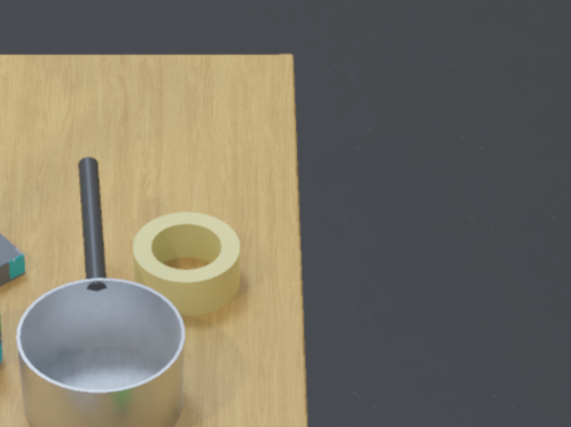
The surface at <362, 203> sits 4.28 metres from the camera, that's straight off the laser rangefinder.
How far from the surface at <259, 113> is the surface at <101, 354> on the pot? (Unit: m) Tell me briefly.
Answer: It comes to 0.45 metres.
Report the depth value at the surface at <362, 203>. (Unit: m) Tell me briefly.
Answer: It's 4.28 metres away.
